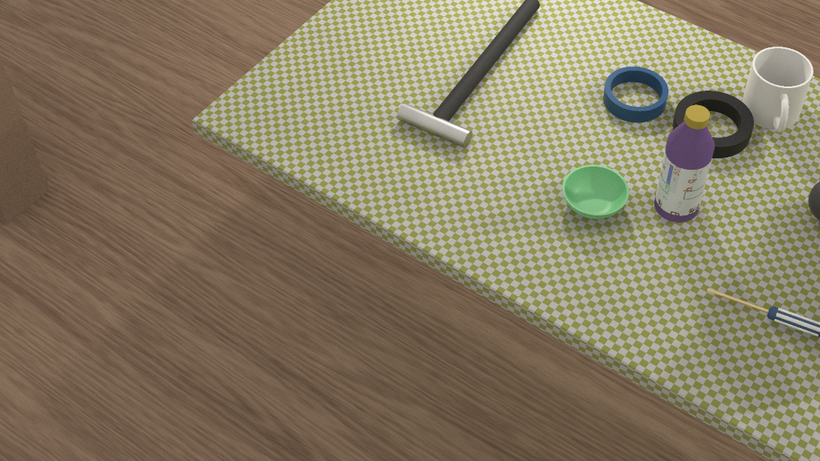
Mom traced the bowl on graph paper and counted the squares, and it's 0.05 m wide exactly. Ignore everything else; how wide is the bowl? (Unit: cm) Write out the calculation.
Physical span ≈ 5.0 cm (as stated)
Answer: 5.0 cm
